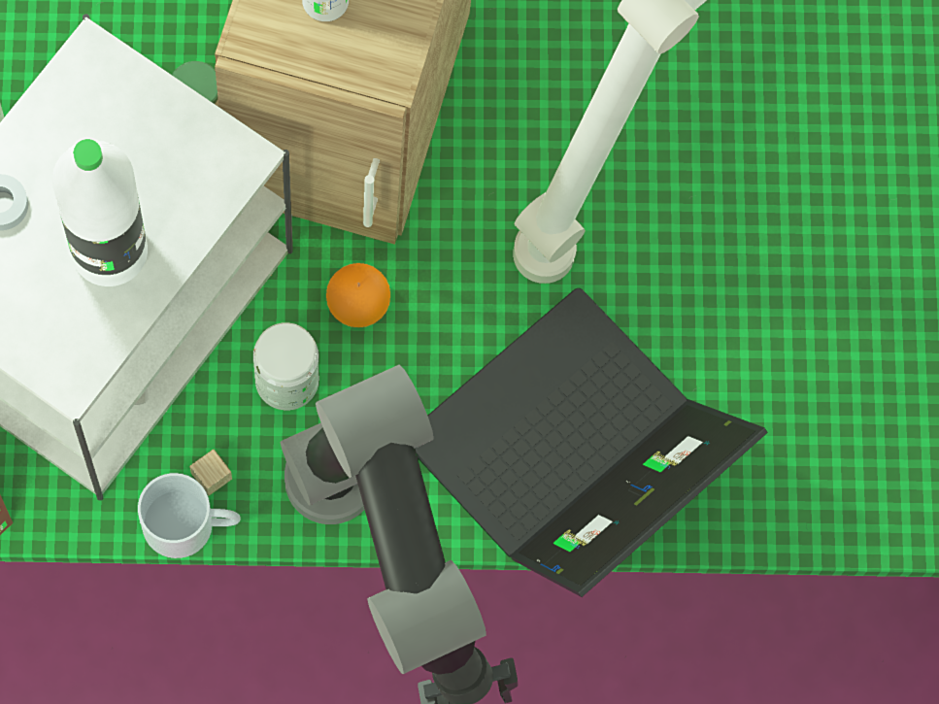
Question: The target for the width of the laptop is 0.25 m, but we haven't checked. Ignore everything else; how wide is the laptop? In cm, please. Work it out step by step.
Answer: Depth ~ 356.1 cm
Edge pixels: (481, 527), (659, 369)
Apparent size = sqrt((659 - 481)**2 + (527 - 369)**2) = 238 px
Focal length ~ 2860 px
Physical size = depth * apparent size / focal length = 356.1 * 238 / 2860 = 29.6 cm
